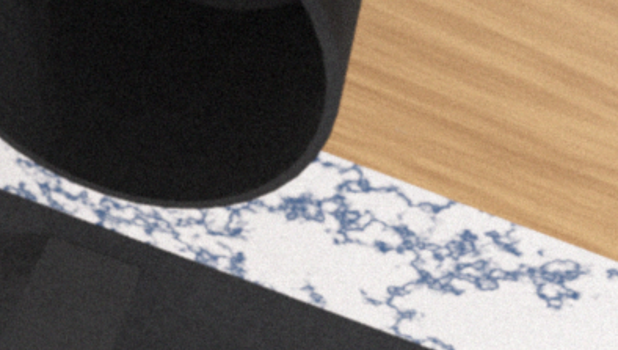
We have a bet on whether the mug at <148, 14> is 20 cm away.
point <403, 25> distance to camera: 24.6 cm
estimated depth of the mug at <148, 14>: 23.6 cm
